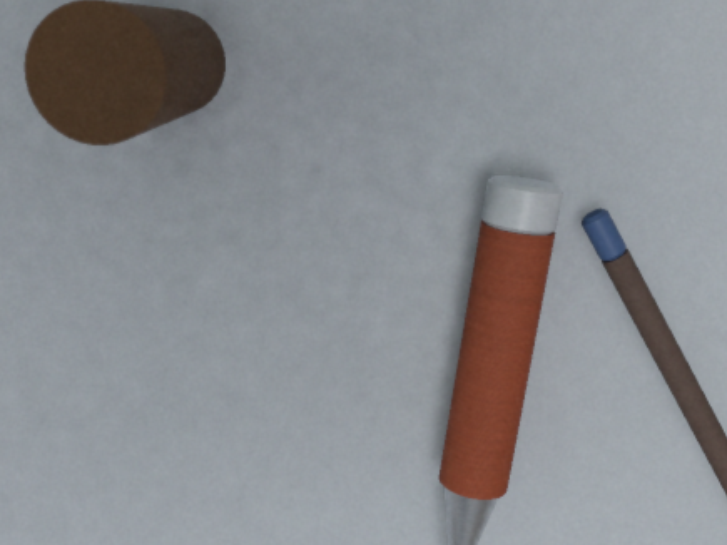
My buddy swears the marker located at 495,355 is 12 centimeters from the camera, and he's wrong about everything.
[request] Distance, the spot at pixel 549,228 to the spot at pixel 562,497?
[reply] Approximately 8 centimeters.
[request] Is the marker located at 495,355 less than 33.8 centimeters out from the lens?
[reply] Yes.
